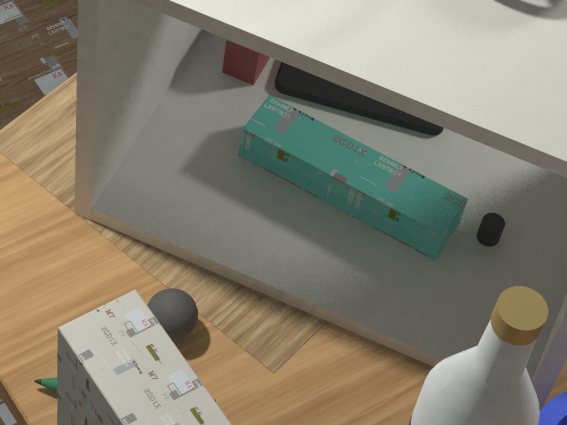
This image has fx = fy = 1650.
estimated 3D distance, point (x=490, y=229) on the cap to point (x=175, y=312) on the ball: 0.26 m
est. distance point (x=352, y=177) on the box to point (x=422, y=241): 0.08 m
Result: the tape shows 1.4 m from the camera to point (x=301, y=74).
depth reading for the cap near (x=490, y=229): 1.31 m
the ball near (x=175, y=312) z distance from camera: 1.23 m
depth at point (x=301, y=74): 1.4 m
